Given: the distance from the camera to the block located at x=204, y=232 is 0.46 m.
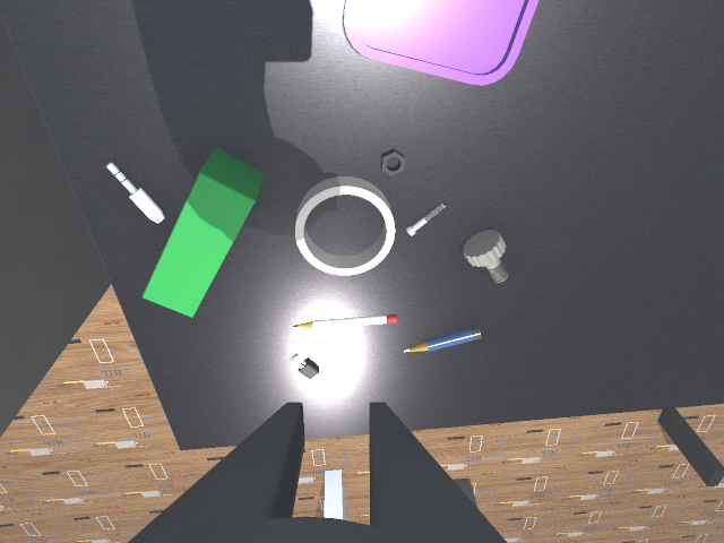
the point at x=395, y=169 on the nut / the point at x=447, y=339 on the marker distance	0.26 m
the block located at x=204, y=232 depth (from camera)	0.46 m
